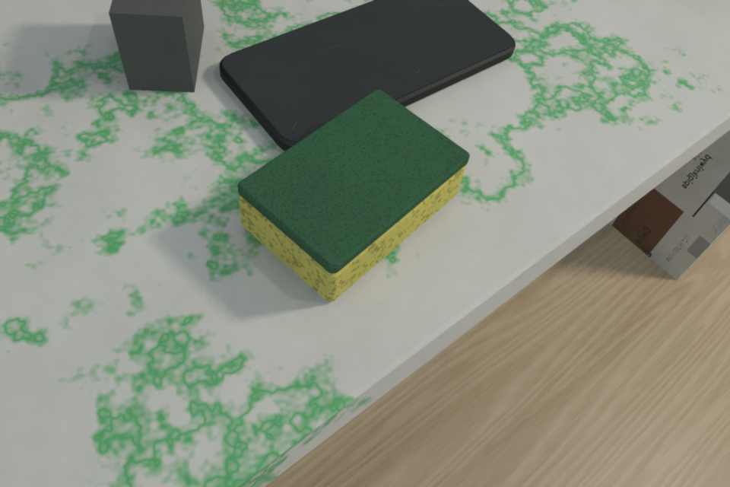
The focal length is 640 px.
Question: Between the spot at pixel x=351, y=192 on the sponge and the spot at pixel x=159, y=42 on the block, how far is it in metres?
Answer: 0.126 metres

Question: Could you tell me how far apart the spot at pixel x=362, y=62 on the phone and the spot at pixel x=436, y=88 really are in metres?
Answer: 0.043 metres

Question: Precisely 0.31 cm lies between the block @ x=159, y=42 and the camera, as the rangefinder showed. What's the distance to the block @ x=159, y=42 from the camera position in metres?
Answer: That 0.31 cm doesn't fit this picture. I'd estimate 0.31 metres.

